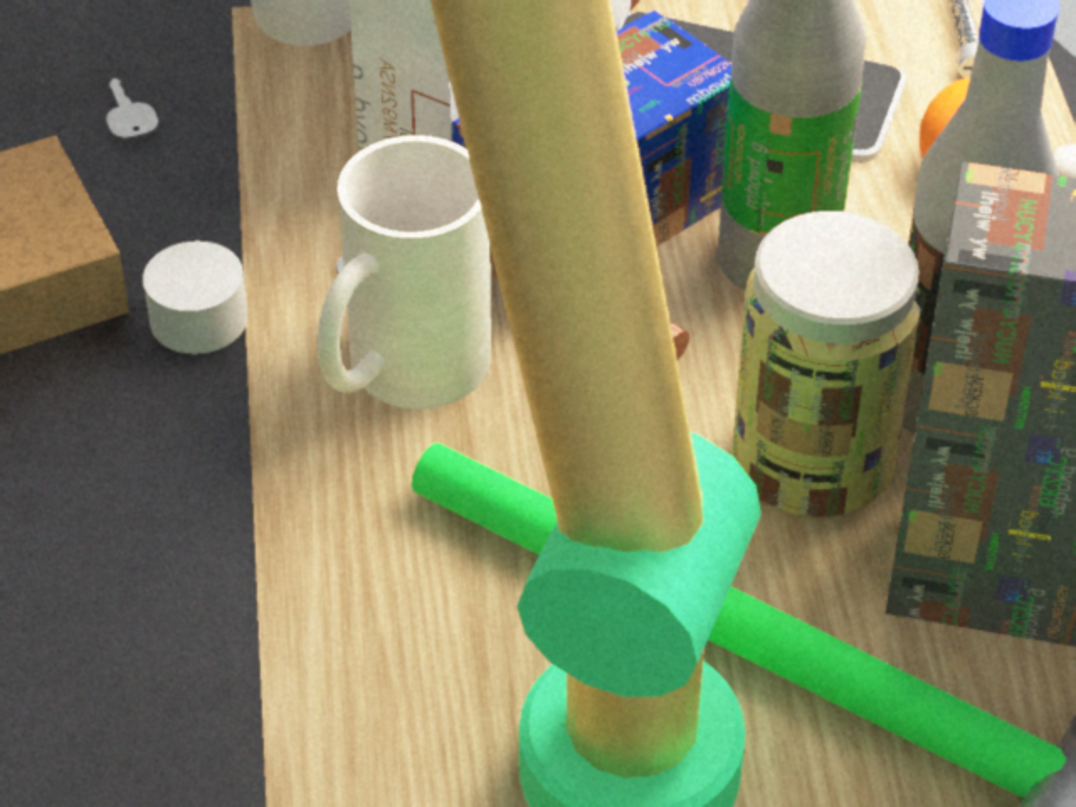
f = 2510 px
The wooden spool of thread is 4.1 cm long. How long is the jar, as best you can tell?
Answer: 13.7 cm
